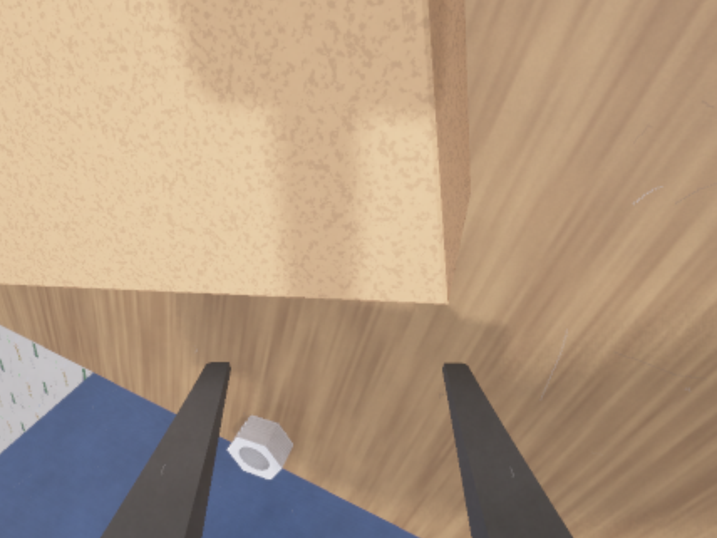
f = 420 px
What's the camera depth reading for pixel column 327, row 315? About 198 mm.
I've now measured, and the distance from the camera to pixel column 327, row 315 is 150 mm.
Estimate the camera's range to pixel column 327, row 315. 150 mm.
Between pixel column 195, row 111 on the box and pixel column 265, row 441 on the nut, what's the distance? About 156 mm.
